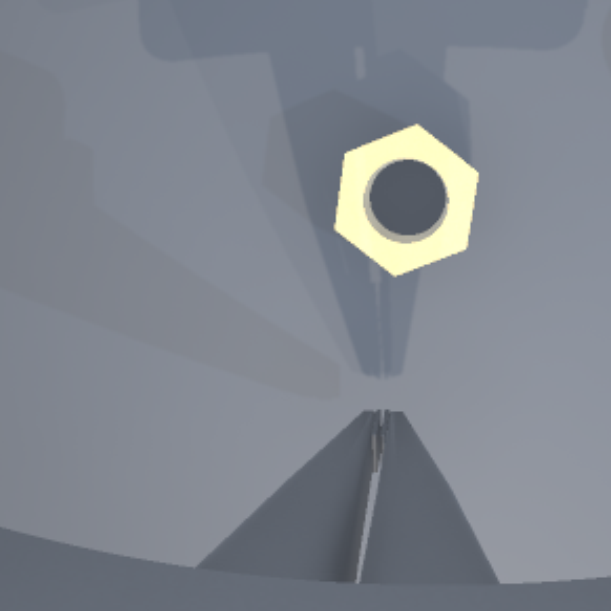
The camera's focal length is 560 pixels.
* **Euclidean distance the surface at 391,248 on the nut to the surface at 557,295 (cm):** 5.1
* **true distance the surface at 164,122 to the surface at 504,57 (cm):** 9.7
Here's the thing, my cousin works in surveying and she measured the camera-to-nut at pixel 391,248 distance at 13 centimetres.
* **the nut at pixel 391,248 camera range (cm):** 13
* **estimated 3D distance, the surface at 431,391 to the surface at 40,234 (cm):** 13.2
